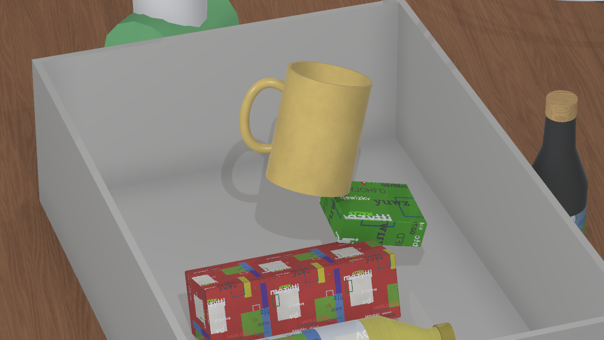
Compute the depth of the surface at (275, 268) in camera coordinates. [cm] 274 cm
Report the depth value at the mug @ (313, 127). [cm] 275 cm
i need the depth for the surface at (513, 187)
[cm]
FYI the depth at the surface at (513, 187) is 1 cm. I think there's been a mix-up: it looks like 276 cm, not 1 cm.
